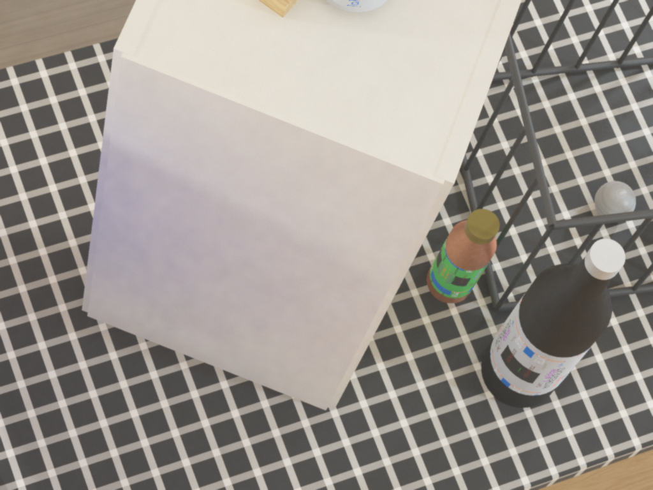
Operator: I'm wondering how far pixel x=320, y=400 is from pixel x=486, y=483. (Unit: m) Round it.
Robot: 0.2 meters
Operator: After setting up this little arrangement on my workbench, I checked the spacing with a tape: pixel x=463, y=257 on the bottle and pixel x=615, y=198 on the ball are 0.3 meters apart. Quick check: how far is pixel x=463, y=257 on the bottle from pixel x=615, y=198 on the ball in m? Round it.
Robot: 0.3 meters
